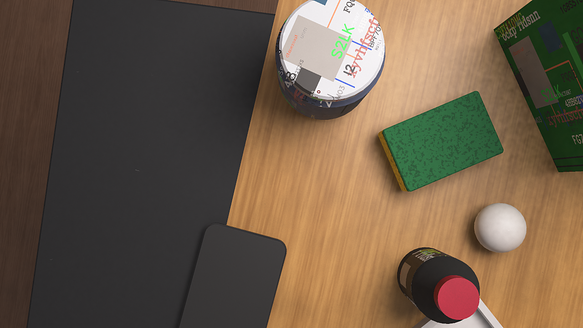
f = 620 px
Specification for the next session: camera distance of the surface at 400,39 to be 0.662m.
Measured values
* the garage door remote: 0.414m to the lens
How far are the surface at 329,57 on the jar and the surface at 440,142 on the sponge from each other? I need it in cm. 14.2 centimetres
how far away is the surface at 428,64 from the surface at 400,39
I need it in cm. 3.4 centimetres
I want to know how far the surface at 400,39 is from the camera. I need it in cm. It's 56.2 centimetres away.
